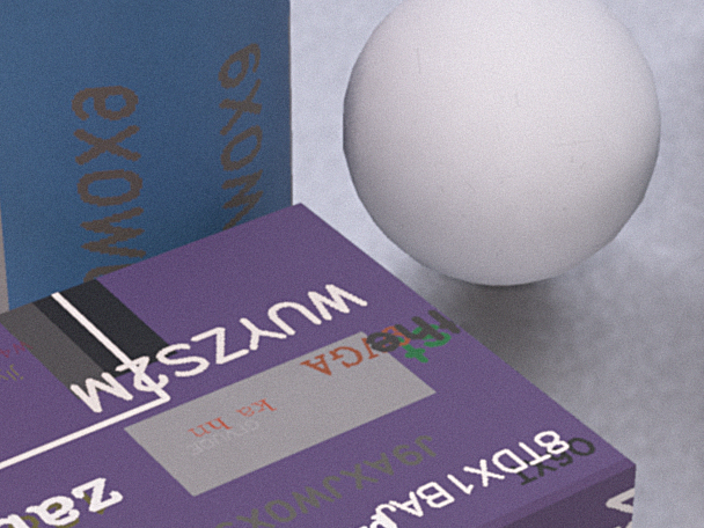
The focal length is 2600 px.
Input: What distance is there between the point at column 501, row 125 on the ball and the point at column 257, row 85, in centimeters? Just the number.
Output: 5.4
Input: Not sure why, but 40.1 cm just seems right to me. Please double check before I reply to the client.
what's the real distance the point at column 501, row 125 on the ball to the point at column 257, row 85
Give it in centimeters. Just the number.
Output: 5.4
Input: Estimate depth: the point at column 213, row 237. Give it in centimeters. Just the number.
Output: 32.4
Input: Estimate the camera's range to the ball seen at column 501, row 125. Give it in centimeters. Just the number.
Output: 36.7
